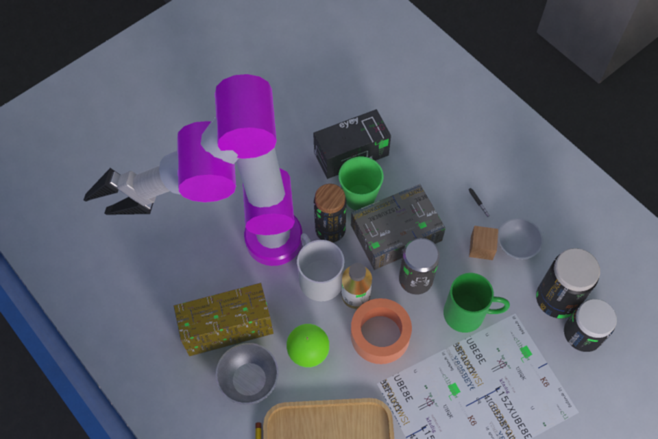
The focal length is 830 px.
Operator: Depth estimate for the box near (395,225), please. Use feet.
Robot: 5.2 feet.
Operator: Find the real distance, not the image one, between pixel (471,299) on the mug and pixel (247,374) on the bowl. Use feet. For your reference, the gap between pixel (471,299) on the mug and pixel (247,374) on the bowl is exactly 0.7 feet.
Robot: 0.7 feet.
